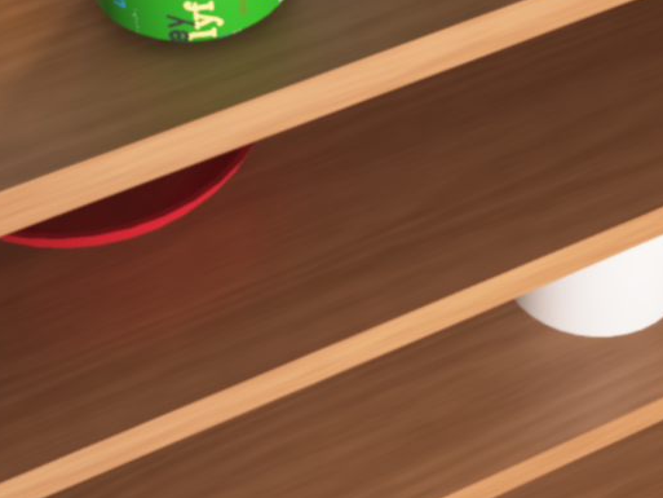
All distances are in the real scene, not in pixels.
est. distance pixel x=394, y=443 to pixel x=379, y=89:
10 inches
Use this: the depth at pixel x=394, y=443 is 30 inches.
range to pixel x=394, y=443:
30 inches
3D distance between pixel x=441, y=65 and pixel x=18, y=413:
8 inches
